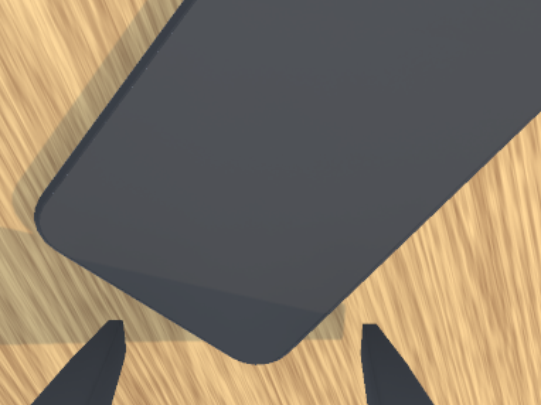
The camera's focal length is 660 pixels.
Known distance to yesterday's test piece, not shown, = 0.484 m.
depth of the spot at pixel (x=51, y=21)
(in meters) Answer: Roughly 0.146 m from the viewpoint.
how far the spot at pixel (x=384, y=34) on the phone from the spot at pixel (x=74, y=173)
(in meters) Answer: It comes to 0.078 m.
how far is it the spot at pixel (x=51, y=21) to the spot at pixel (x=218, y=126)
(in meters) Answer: I get 0.044 m.
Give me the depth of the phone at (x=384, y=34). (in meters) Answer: Estimated at 0.139 m.
